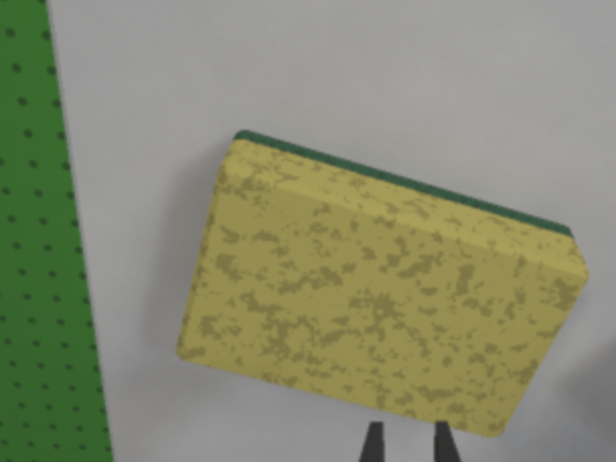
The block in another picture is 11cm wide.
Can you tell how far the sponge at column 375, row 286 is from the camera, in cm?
19cm
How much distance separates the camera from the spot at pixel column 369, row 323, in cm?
20cm
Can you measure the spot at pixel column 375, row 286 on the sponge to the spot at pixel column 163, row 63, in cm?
8cm
